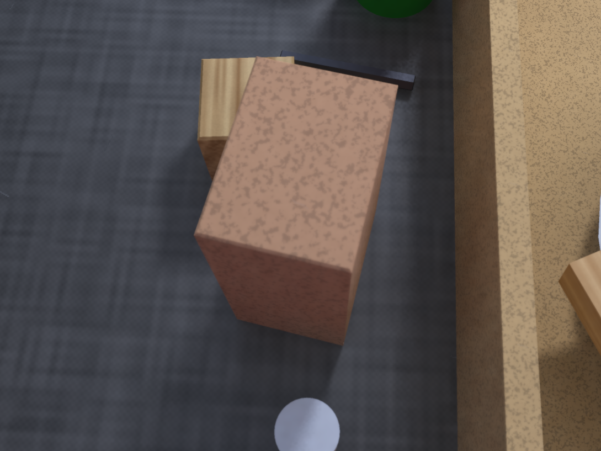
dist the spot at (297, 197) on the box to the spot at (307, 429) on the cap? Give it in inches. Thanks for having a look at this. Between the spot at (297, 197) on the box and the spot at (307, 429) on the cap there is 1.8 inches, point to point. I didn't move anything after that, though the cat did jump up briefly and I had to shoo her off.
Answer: 1.8 inches
